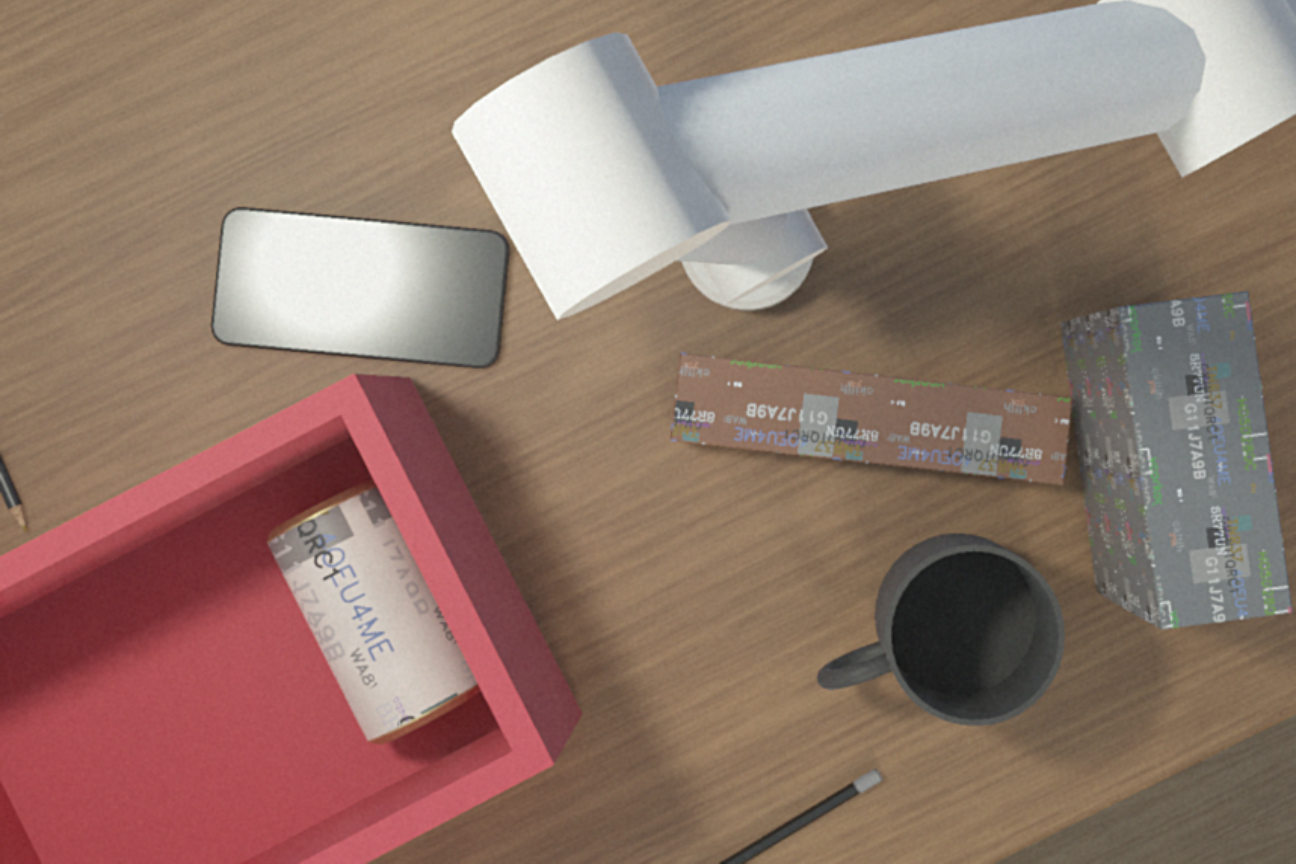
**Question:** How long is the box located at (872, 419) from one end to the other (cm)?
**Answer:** 20.2

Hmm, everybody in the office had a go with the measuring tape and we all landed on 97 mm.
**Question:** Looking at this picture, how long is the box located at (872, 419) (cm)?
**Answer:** 9.7

